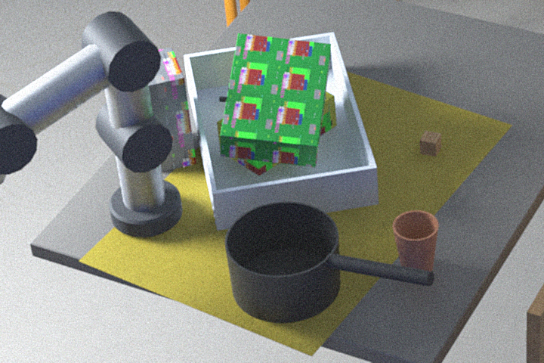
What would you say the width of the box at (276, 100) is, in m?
About 0.15 m.
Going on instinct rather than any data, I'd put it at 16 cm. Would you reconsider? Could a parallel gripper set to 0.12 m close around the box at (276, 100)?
no
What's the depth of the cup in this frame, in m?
2.76 m or so.
